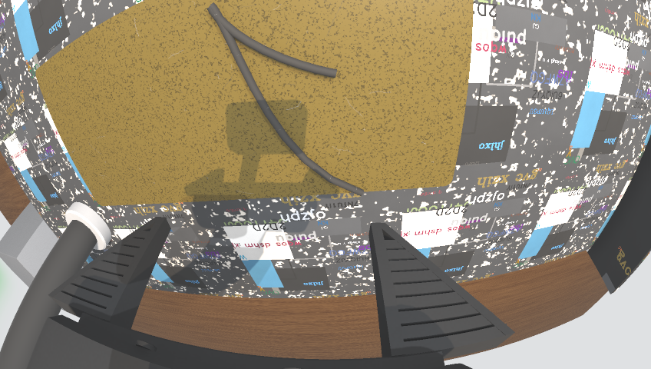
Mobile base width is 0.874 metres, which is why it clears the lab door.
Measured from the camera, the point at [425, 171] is 0.243 metres away.
